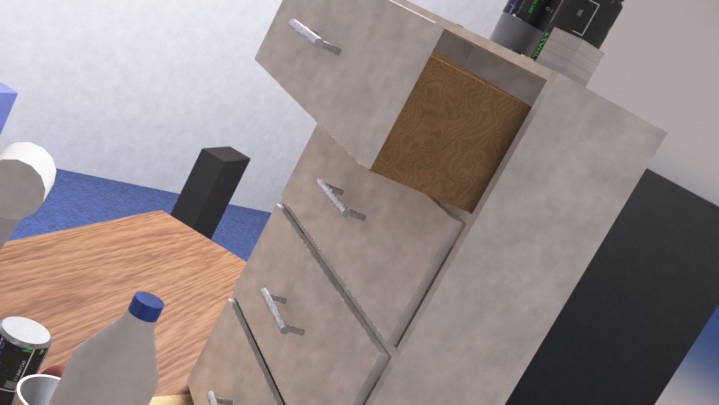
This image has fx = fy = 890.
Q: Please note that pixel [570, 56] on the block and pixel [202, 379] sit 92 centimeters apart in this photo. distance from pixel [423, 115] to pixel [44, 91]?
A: 449.7 centimeters.
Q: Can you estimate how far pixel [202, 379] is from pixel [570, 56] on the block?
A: 92 centimeters.
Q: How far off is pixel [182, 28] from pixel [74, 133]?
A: 92.3 centimeters.
